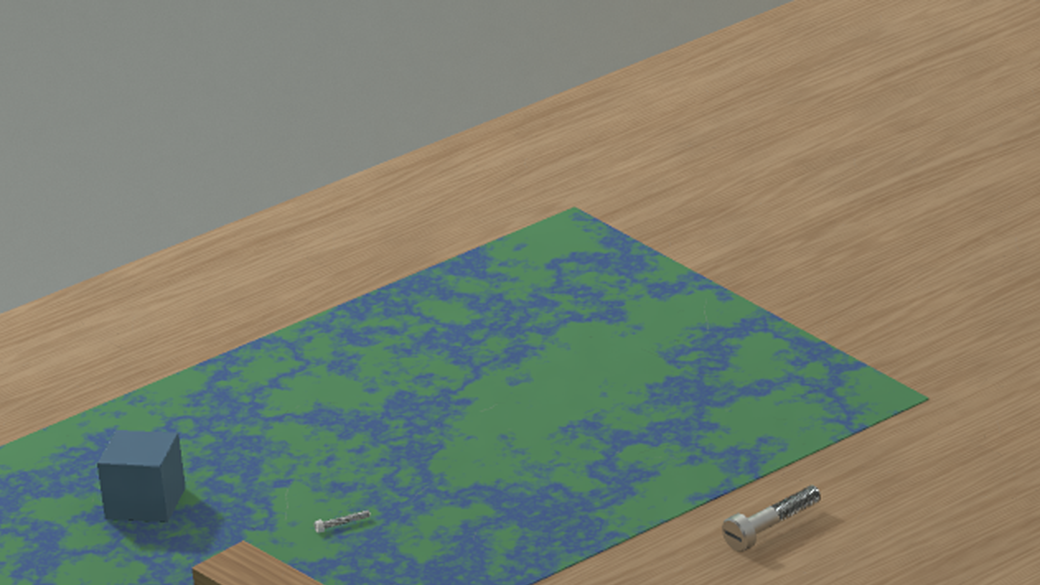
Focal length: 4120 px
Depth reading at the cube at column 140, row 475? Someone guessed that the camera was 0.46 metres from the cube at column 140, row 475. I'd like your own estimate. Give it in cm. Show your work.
Actual span ≈ 5.5 cm
Edges: (99, 476), (183, 476)
Span in pixels = 183 - 99 = 84 px
Depth = focal length × actual span / span in pixels = 4120 × 5.5 / 84 = 269.8 cm
